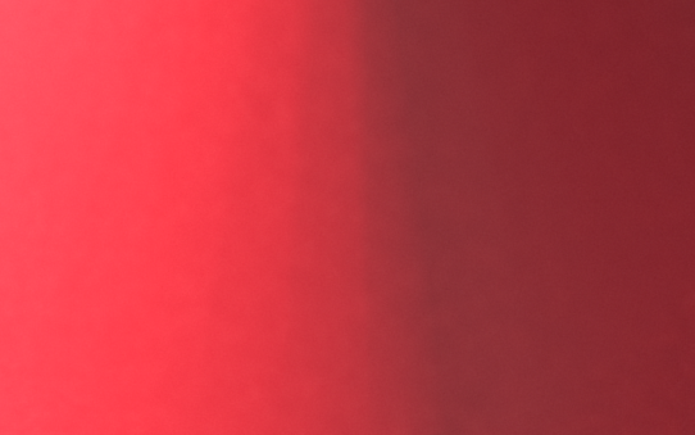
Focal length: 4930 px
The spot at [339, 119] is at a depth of 15.8 inches.
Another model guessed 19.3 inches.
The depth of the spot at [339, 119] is 15.8 inches.
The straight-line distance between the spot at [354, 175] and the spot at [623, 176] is 1 inch.
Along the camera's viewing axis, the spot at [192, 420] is 16.5 inches out.
